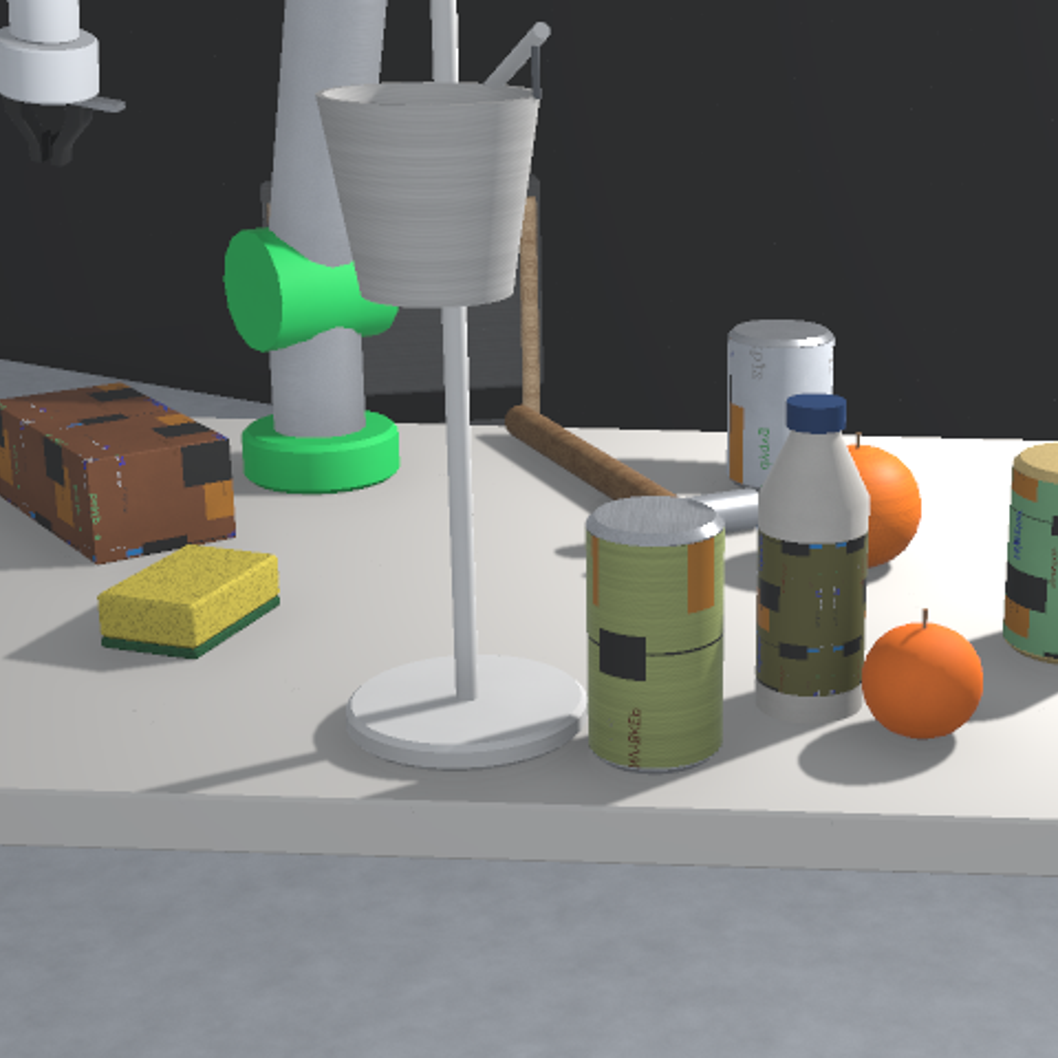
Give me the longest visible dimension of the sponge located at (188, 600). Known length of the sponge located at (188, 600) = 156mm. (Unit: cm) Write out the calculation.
Actual span = 15.6 cm (as stated)
No estimate is needed, so the answer is 15.6 cm.
